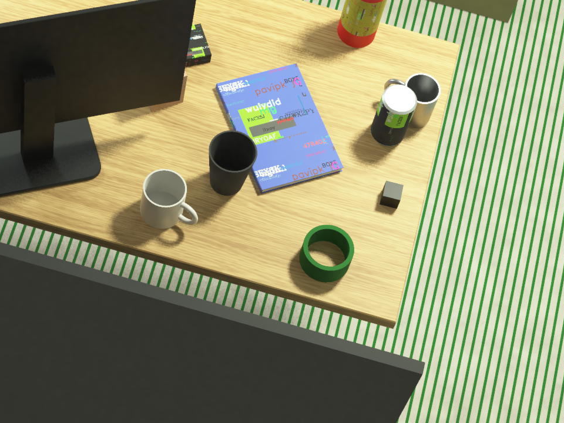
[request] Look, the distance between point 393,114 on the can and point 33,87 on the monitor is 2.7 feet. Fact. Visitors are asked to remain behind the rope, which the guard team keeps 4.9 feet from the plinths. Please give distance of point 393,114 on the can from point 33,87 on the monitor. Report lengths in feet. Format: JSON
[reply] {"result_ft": 2.7}
